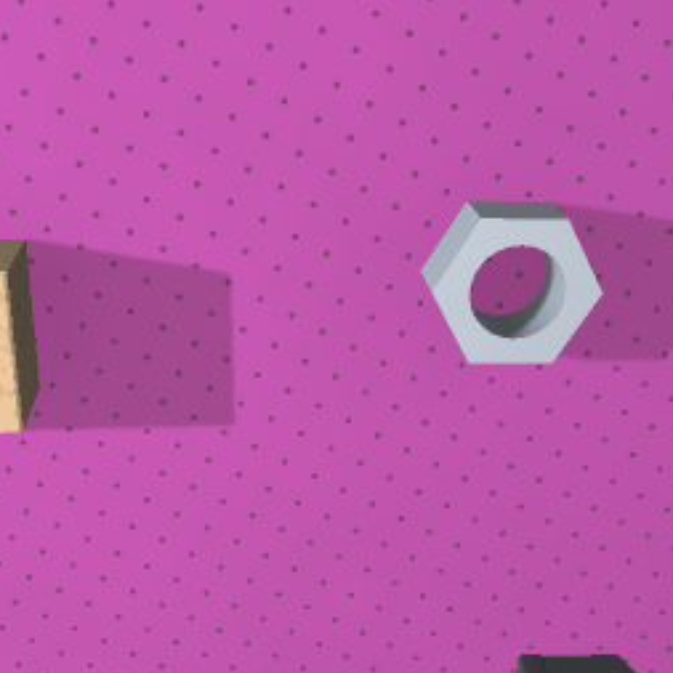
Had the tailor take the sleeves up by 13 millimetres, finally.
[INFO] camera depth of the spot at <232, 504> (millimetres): 361
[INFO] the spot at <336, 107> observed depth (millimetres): 328
